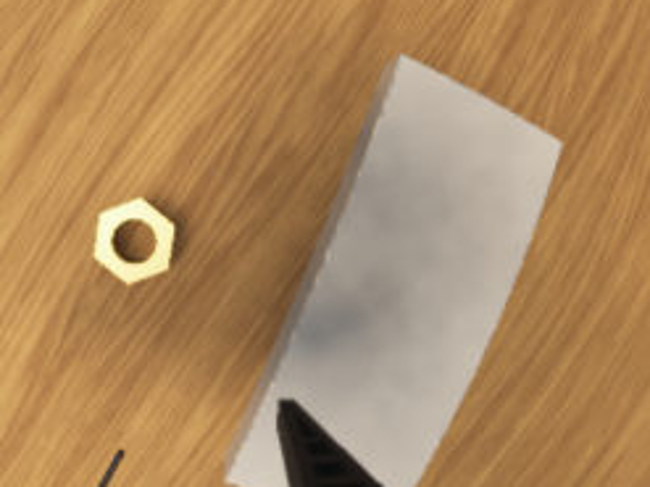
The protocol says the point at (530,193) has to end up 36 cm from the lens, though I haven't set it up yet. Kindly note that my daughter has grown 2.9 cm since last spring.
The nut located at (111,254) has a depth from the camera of 16.9 cm.
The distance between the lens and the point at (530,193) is 18.9 cm.
